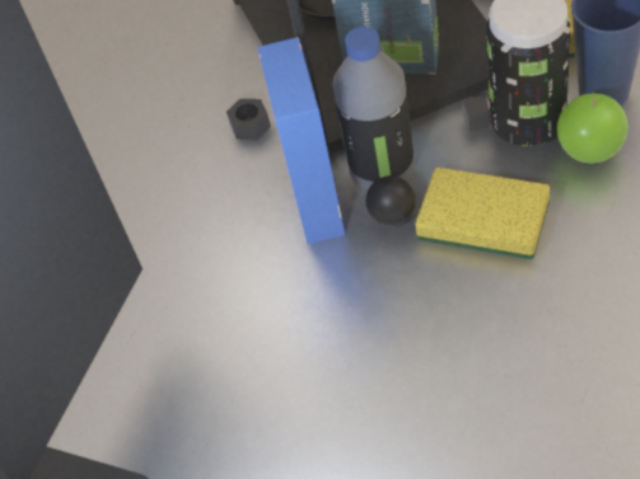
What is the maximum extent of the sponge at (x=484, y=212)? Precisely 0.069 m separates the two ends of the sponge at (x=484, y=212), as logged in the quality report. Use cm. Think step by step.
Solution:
True size ≈ 6.9 cm (given)
There's nothing to calculate: the length is 6.9 cm.
